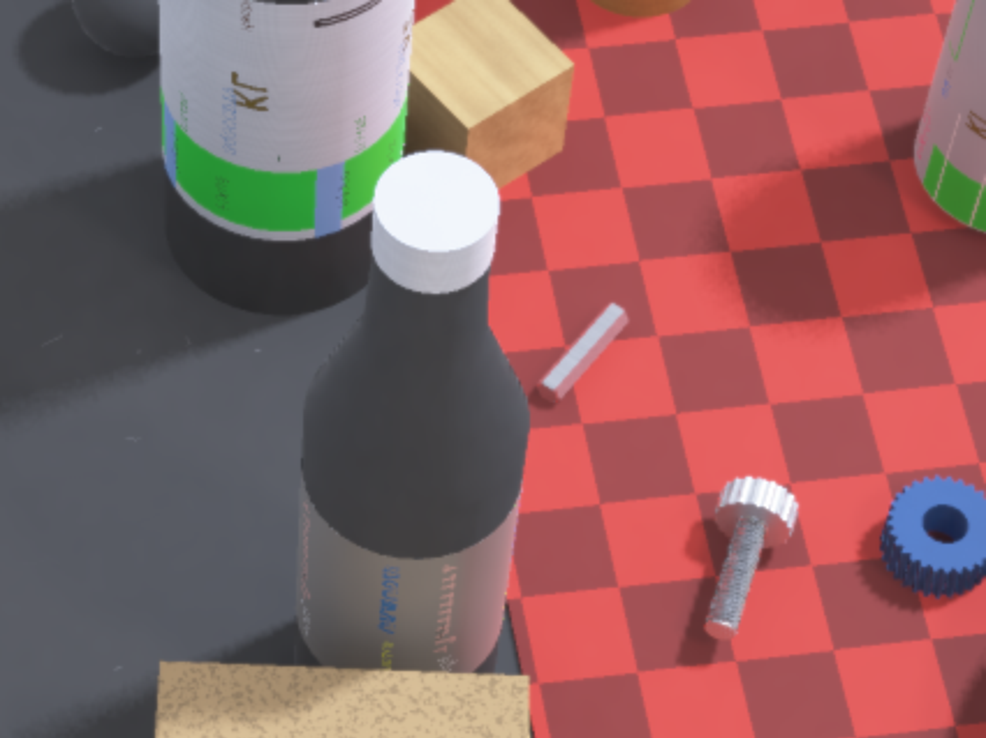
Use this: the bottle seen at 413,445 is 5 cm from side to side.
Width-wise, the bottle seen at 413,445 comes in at 5 cm.
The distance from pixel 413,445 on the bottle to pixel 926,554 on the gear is 19 cm.
